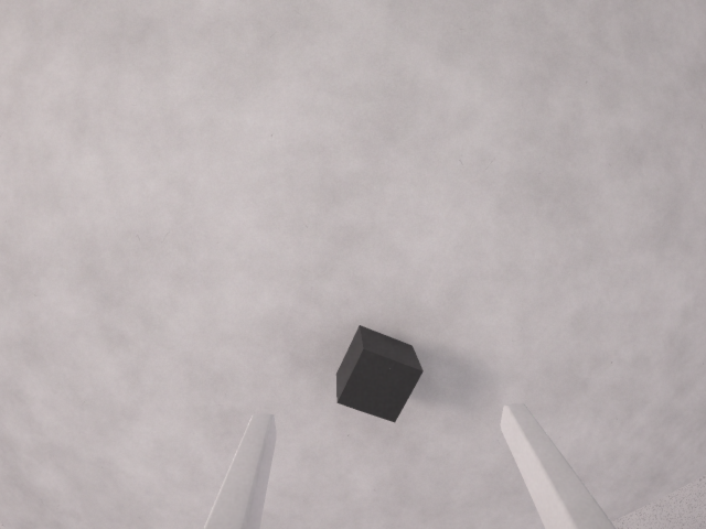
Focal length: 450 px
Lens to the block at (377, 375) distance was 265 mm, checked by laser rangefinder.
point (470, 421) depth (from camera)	322 mm.
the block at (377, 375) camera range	265 mm.
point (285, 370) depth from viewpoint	305 mm.
